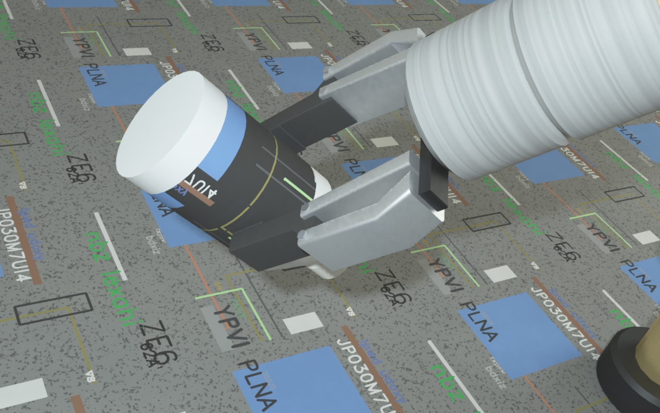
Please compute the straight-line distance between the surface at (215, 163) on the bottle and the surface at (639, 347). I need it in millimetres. Approximately 446 millimeters.
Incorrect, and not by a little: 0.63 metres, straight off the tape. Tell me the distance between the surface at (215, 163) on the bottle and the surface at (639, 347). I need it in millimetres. I get 630 millimeters.
